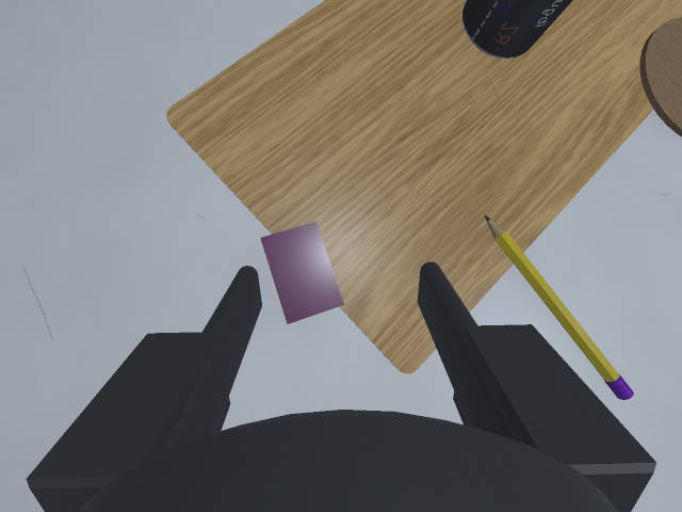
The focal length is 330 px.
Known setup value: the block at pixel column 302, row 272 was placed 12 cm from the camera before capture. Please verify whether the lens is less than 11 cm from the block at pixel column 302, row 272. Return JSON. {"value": false}
